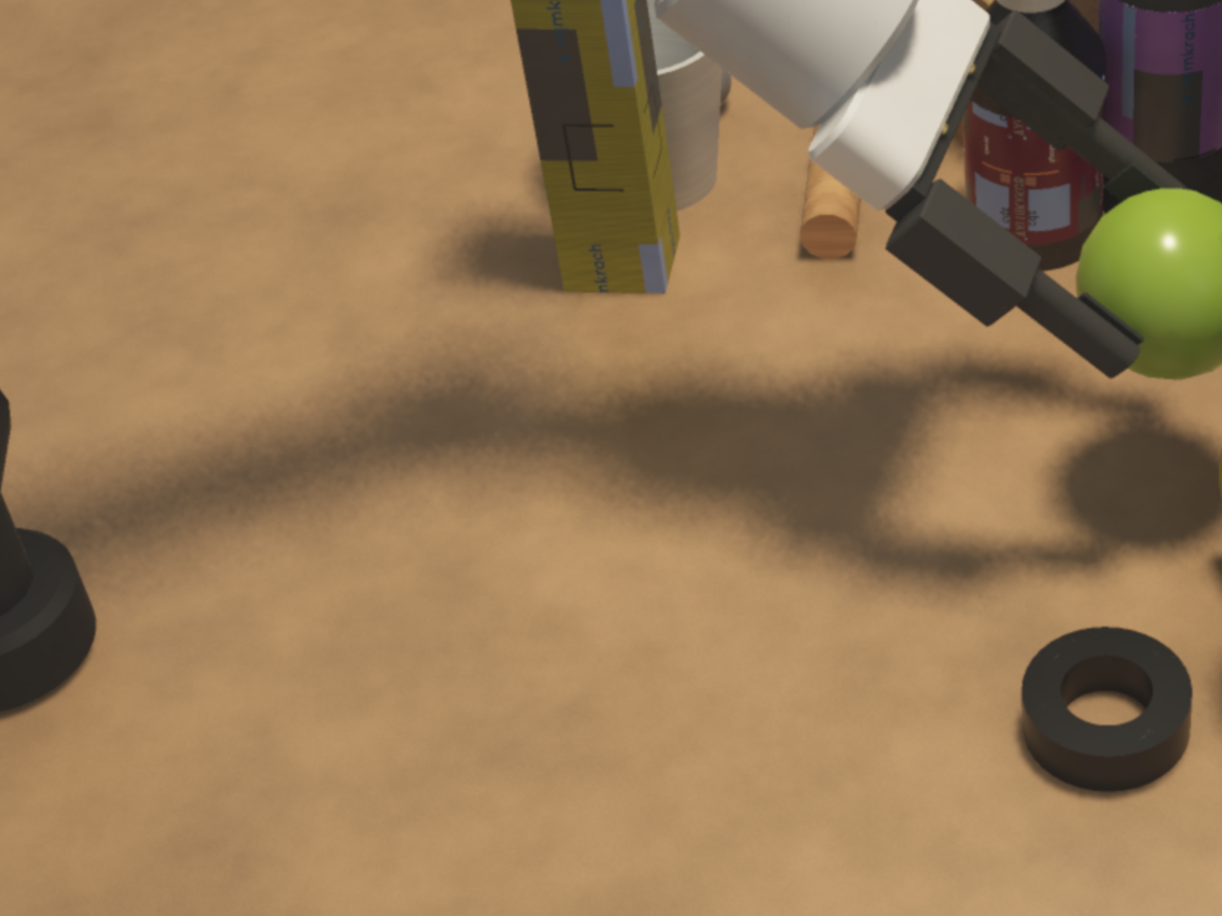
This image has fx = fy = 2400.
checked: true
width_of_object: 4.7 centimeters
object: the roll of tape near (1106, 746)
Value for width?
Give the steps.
Physical span ≈ 4.7 cm (given)
No estimate is needed, so the answer is 4.7 cm.
